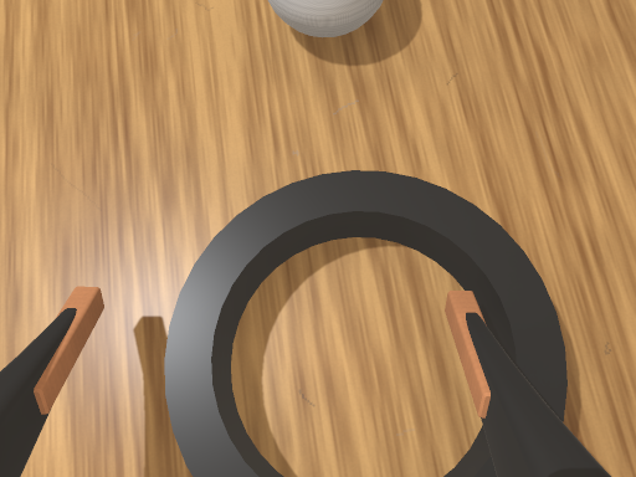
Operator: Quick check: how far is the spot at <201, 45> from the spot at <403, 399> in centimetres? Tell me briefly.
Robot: 13.7 centimetres
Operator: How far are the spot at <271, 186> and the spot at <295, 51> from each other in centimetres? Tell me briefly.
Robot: Around 5.1 centimetres.
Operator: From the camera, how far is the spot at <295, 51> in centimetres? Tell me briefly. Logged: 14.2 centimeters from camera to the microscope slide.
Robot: About 19.4 centimetres.
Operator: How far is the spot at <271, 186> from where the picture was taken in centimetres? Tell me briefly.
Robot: Its depth is about 17.9 centimetres.
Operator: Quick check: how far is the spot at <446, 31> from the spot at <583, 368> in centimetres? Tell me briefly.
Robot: Approximately 11.8 centimetres.
